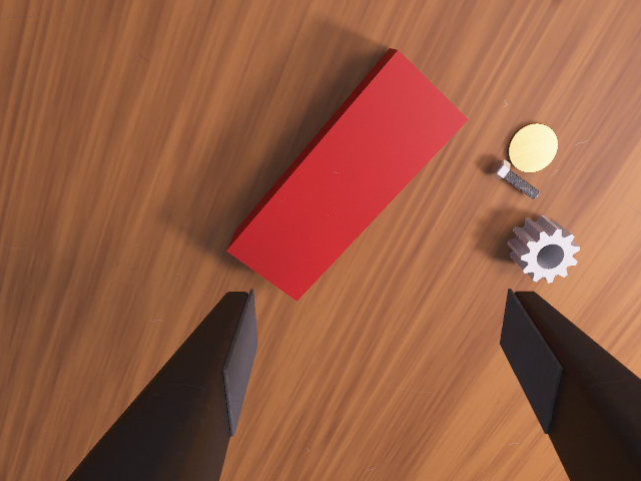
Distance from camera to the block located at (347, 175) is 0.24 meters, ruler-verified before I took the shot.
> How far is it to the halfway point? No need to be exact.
0.12 meters.
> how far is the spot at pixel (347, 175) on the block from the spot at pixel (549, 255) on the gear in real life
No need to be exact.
About 0.13 meters.
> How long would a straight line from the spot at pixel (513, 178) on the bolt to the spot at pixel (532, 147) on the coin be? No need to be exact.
About 0.02 meters.
